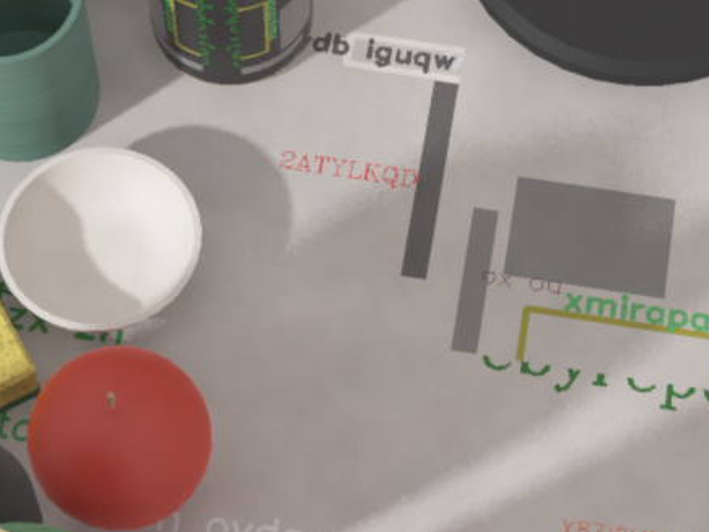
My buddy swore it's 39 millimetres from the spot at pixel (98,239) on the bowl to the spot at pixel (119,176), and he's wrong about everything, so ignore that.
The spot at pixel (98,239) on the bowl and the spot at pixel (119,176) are 29 millimetres apart.
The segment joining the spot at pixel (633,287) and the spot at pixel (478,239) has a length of 70 millimetres.
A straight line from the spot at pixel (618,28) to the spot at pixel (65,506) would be 333 millimetres long.
